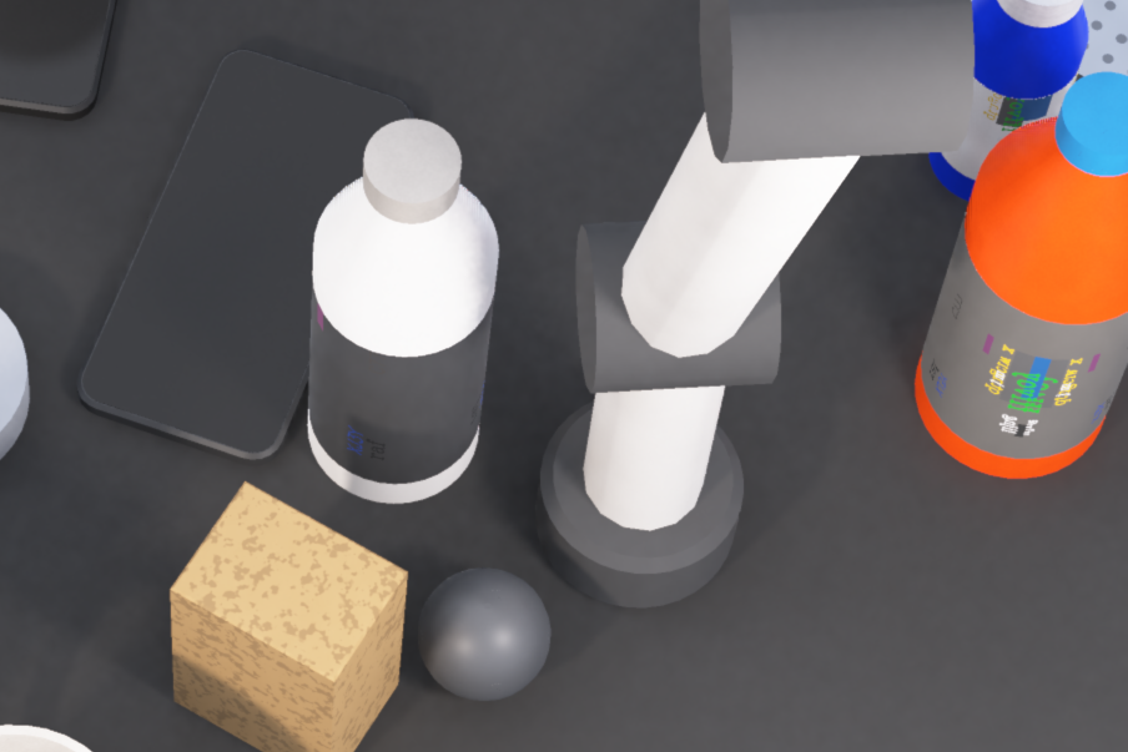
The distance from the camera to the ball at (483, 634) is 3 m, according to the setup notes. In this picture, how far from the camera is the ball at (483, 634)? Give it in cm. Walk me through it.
Depth ≈ 300.0 cm, as given
There's nothing to calculate: the depth is 300.0 cm.
